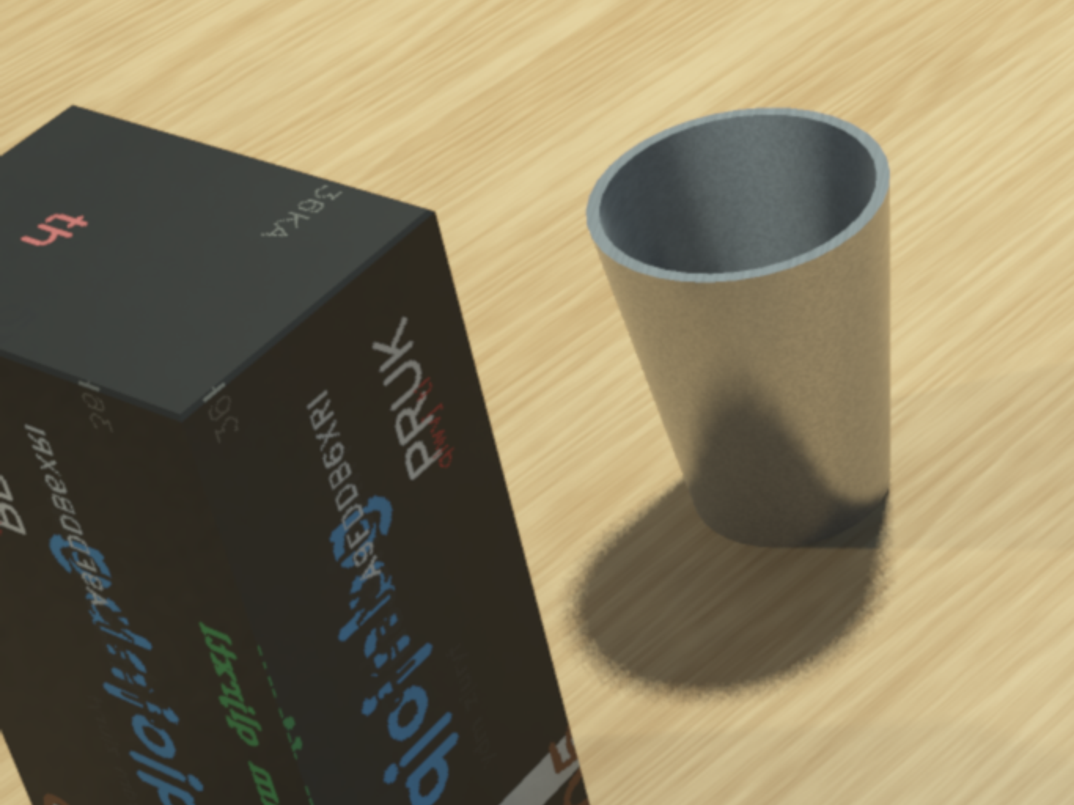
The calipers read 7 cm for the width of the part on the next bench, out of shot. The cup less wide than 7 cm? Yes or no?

Yes

